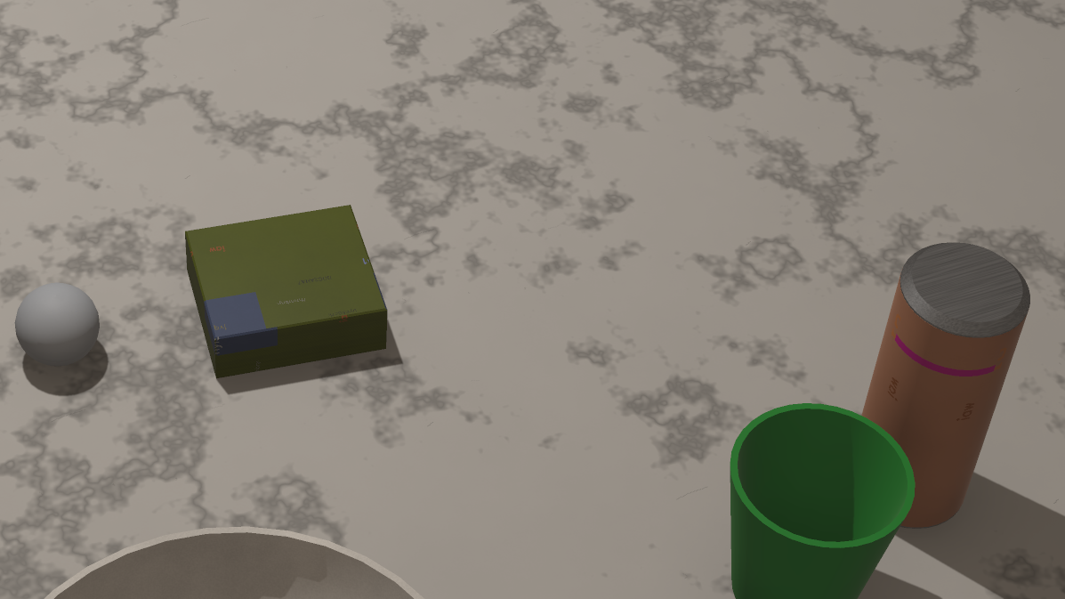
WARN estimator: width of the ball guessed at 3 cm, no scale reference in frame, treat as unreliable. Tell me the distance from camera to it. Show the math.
Actual size ~ 3.8 cm
Edges: (15, 324), (99, 324)
Size in pixels = 99 - 15 = 84 px
Focal length ~ 2200 px
Depth = focal length * actual size / size in pixels = 2200 * 3.8 / 84 = 99.5 cm
